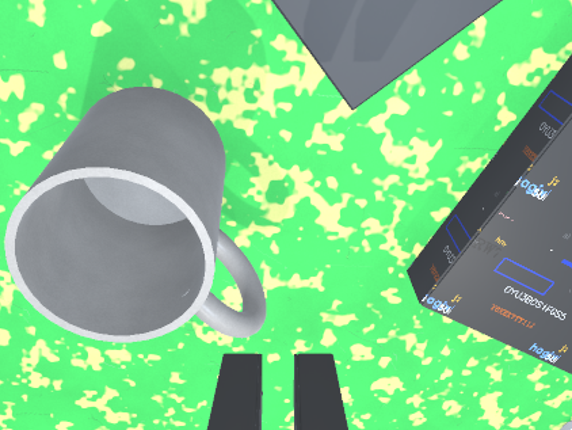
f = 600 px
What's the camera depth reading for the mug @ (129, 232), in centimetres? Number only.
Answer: 26.6
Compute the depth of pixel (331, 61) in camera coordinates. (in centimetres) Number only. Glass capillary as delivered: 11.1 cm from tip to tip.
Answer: 19.8
